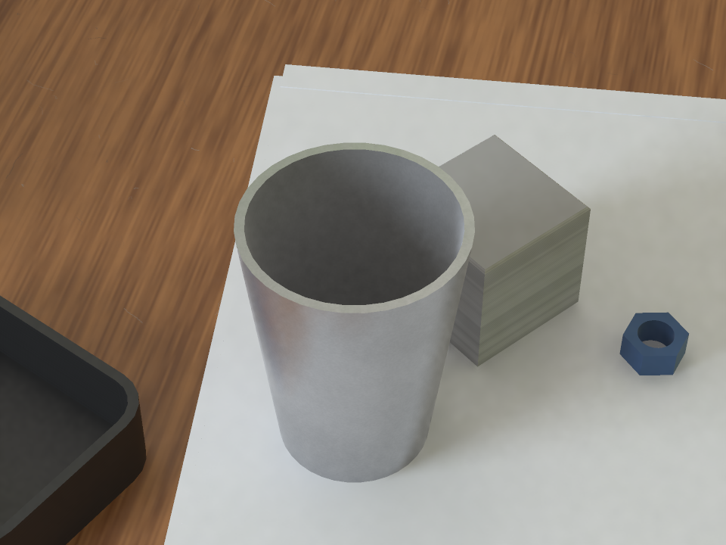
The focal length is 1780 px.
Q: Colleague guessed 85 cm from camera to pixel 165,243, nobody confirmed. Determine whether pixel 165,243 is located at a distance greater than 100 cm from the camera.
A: yes
